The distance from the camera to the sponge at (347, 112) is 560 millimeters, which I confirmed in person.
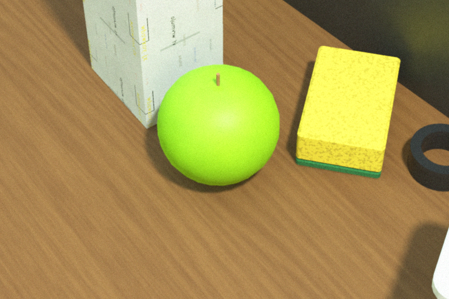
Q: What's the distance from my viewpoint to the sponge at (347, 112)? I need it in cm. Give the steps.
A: Depth = 56.0 cm (your figure)
Answer: 56.0 cm
